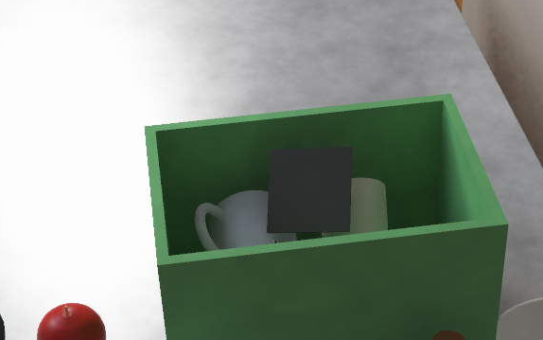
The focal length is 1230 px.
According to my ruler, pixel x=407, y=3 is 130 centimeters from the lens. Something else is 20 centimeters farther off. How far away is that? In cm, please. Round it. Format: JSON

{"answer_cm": 150}

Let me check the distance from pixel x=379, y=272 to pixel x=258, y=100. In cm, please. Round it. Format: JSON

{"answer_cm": 42}

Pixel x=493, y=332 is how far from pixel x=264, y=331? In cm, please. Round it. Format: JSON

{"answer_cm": 16}

